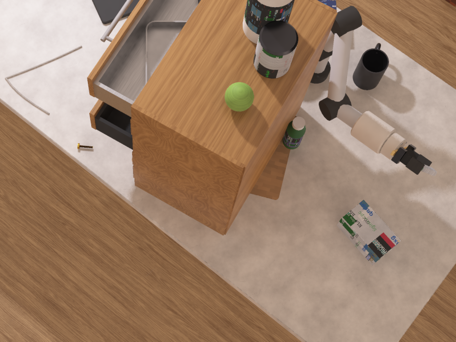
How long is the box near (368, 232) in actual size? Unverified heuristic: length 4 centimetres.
It measures roughly 13 centimetres.
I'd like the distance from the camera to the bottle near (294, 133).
Maybe 220 centimetres.
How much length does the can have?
Around 12 centimetres, longest side.
